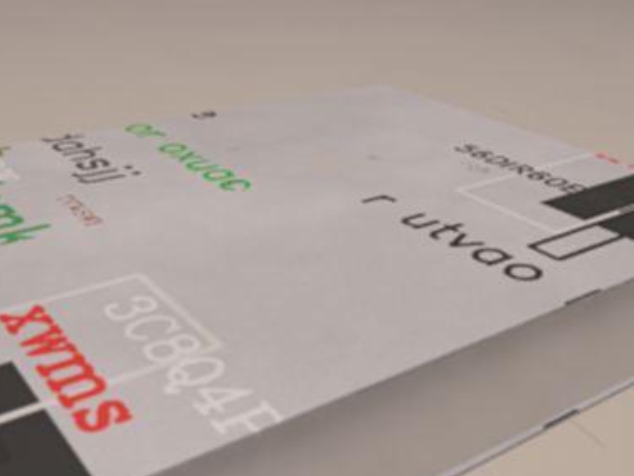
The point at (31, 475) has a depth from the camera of 4.3 in.
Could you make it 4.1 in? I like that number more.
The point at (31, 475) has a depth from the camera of 4.3 in.
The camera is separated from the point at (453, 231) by 7.2 in.
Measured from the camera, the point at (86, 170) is 8.4 in away.
